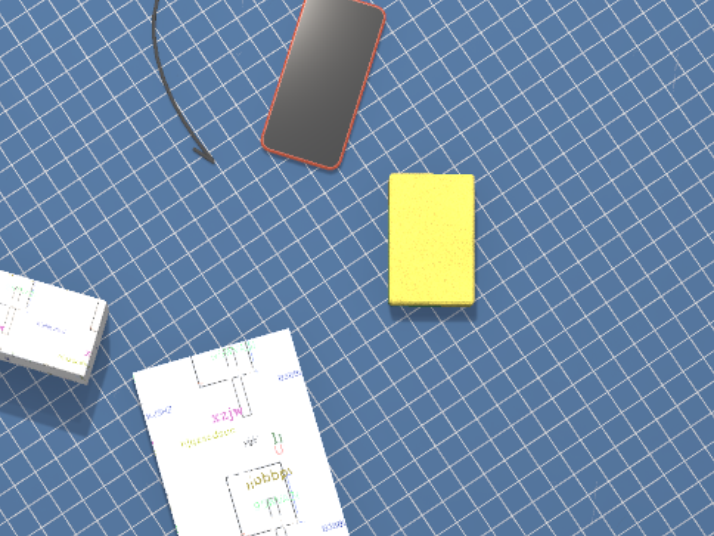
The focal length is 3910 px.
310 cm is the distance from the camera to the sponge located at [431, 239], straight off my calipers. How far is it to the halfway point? 155 cm
